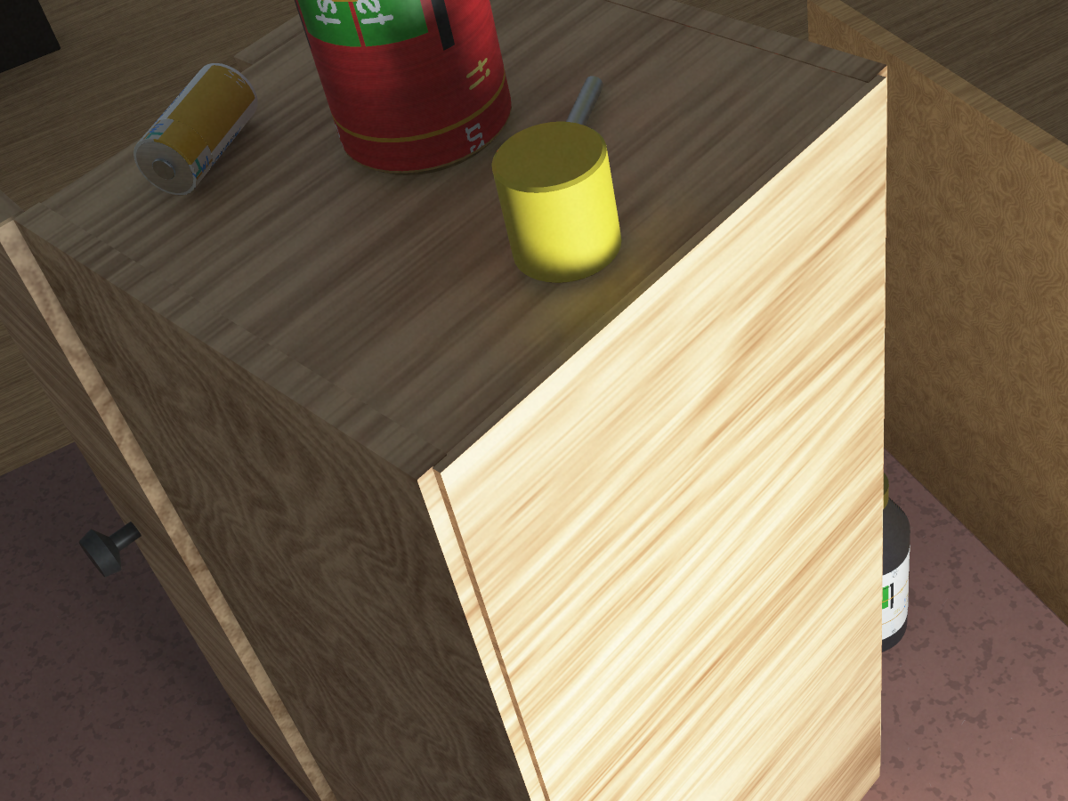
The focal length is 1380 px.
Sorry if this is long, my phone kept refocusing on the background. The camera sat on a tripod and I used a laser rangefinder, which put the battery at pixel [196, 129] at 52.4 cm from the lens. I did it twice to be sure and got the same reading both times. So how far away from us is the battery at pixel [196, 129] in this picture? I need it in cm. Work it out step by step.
Depth = 52.4 cm (your figure)
So the depth is 52.4 cm.
